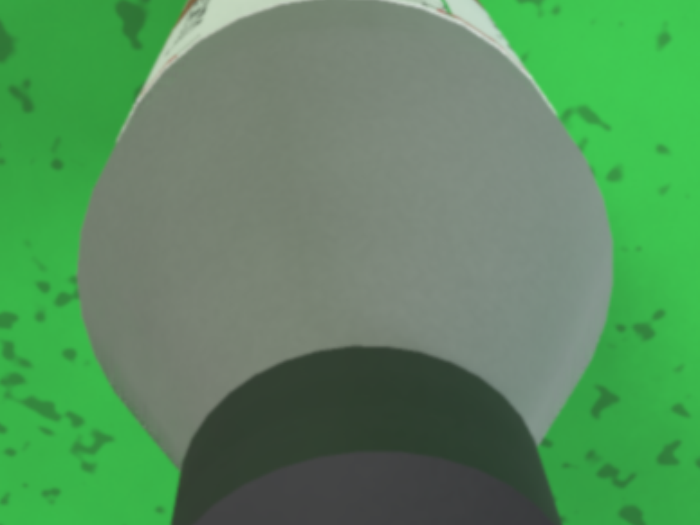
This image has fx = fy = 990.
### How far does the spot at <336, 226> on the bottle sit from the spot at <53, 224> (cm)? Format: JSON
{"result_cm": 15.6}

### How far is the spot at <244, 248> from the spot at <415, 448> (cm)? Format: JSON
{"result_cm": 3}

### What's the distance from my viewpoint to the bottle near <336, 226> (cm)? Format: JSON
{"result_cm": 8.5}

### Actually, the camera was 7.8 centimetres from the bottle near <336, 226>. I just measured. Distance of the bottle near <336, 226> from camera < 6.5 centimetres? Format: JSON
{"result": false}

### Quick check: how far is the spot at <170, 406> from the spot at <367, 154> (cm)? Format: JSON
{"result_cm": 2.6}

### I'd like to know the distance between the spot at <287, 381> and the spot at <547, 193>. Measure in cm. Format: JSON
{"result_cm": 3.5}

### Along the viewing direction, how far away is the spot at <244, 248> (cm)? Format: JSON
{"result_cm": 7.9}

